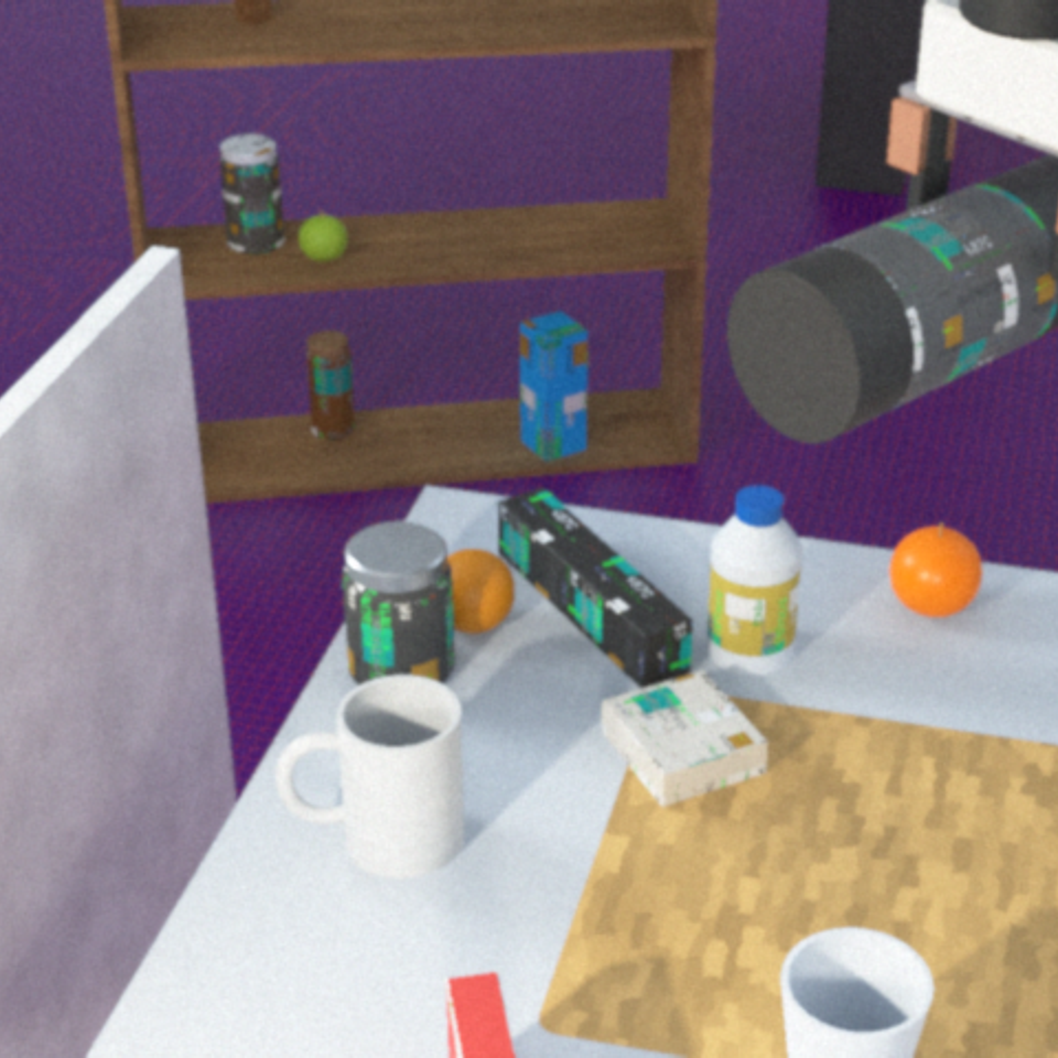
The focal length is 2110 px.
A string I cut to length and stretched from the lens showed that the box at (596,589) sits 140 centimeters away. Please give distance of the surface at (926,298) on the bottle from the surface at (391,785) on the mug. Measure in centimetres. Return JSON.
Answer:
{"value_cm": 41.2}
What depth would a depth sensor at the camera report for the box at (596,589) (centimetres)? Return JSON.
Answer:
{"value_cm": 140}
